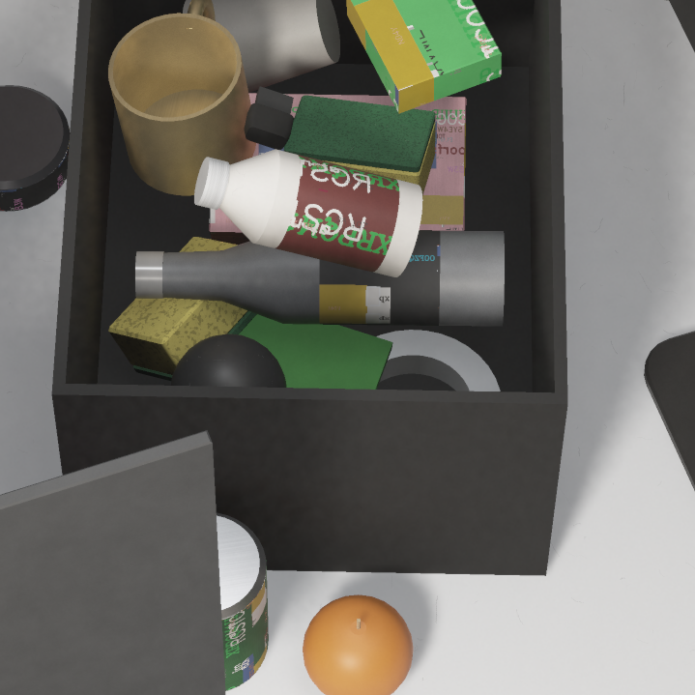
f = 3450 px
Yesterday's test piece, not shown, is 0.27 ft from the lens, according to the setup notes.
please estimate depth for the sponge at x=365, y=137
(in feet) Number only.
7.1
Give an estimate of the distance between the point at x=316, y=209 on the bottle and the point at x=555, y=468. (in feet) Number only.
0.7
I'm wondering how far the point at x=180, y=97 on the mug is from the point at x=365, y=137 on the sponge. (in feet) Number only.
0.5
